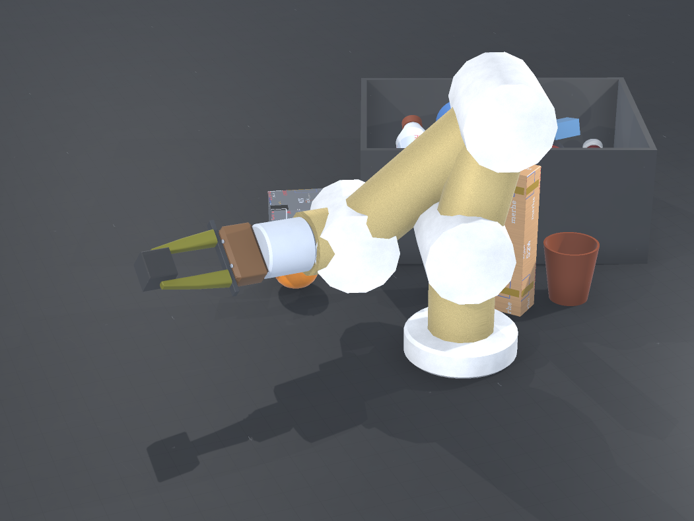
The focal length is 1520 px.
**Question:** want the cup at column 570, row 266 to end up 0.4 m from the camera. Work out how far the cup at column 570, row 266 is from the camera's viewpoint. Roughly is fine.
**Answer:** The cup at column 570, row 266 sits about 2 m away.

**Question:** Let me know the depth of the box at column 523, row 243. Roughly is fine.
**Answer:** About 1.9 m from the camera.

